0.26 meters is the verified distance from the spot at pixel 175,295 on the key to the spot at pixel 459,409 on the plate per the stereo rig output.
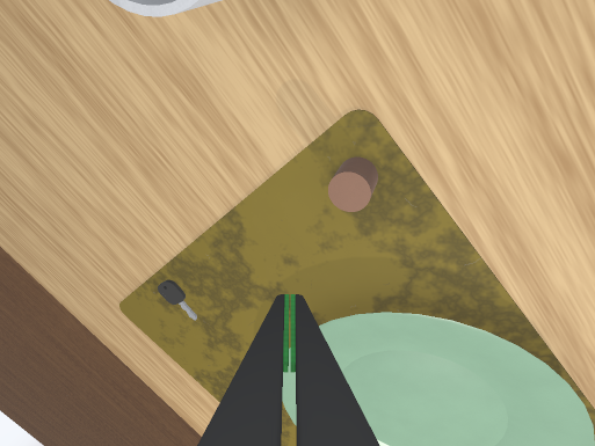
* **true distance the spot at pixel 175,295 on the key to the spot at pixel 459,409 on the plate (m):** 0.26
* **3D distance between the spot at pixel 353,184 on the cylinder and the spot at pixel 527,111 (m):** 0.09
